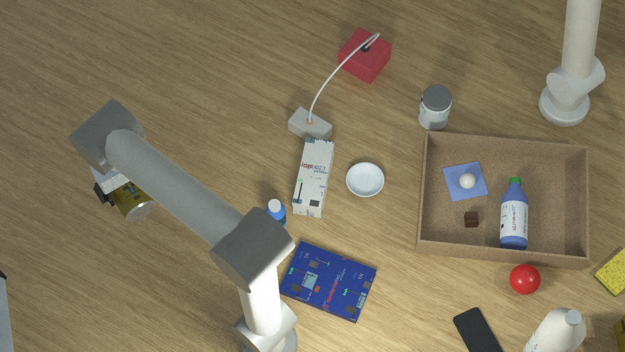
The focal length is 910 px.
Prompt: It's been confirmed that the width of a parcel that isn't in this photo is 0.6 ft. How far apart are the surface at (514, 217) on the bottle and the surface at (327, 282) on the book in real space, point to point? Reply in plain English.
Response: The straight-line distance between the surface at (514, 217) on the bottle and the surface at (327, 282) on the book is 1.5 ft.

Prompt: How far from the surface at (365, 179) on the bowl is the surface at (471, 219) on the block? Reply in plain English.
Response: Taking depth into account, the surface at (471, 219) on the block and the surface at (365, 179) on the bowl are 0.9 ft apart.

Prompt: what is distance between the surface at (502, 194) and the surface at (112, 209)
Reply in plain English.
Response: A straight line from the surface at (502, 194) to the surface at (112, 209) would be 3.2 ft long.

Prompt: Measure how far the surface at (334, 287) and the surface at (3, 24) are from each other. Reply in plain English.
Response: As the crow flies, the surface at (334, 287) to the surface at (3, 24) is 3.9 ft.

